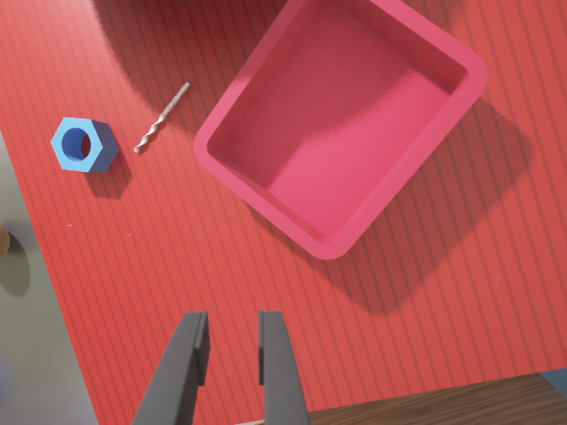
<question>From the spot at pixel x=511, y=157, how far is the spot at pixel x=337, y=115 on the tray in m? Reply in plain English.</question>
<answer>The straight-line distance between the spot at pixel x=337, y=115 on the tray and the spot at pixel x=511, y=157 is 0.094 m.</answer>
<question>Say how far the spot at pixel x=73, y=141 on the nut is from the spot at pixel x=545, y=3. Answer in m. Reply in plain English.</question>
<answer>The Euclidean distance from the spot at pixel x=73, y=141 on the nut to the spot at pixel x=545, y=3 measures 0.277 m.</answer>
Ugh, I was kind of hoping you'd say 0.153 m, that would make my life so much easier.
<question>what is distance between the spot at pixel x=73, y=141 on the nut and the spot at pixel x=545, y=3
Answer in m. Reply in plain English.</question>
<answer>A straight line from the spot at pixel x=73, y=141 on the nut to the spot at pixel x=545, y=3 would be 0.277 m long.</answer>
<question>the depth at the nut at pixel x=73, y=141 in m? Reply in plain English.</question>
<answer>In camera coordinates, the nut at pixel x=73, y=141 has a depth of 0.229 m.</answer>
